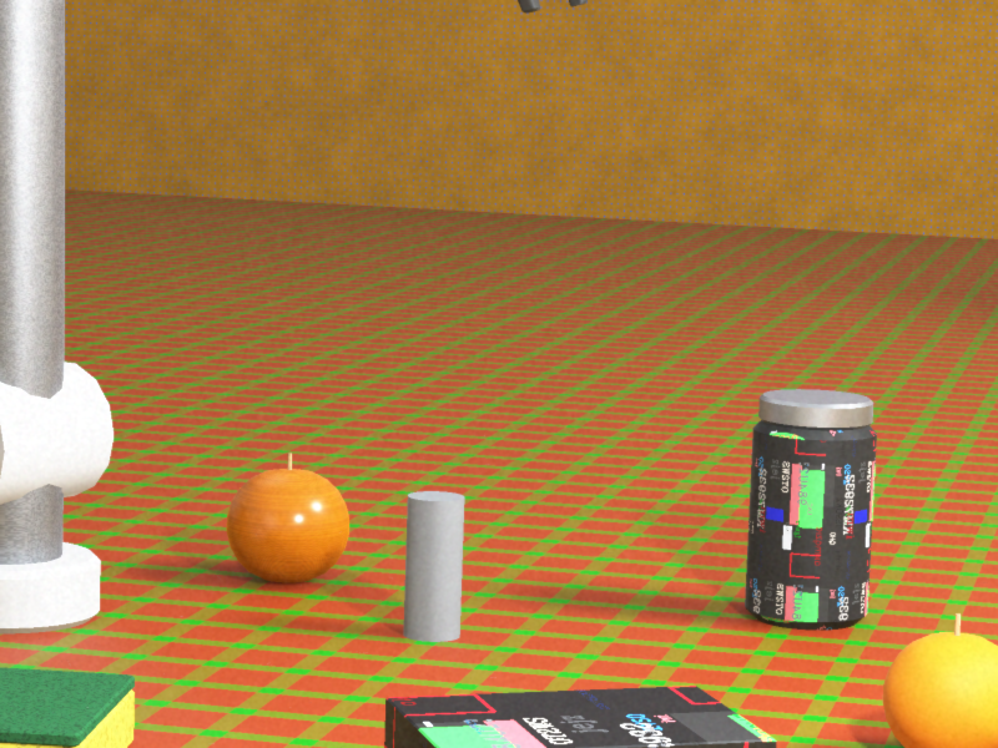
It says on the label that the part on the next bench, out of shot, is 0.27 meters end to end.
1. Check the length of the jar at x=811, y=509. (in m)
About 0.14 meters
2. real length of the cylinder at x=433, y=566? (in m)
About 0.08 meters
